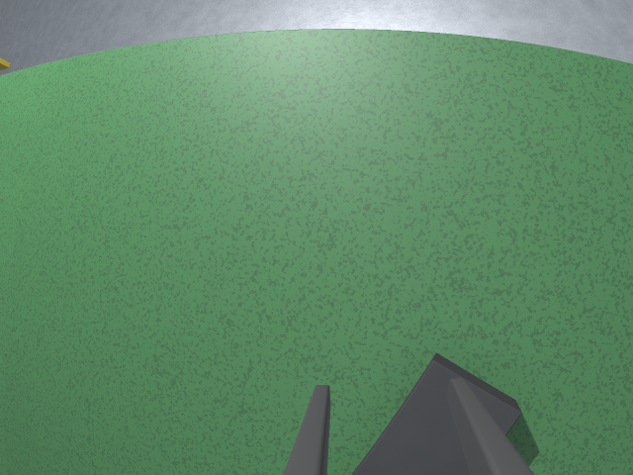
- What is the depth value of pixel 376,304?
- 30.6 cm
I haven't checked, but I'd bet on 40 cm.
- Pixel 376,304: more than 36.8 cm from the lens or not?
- no
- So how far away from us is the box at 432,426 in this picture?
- 24.8 cm
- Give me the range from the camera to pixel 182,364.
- 35.9 cm
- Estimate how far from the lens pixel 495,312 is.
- 27.6 cm
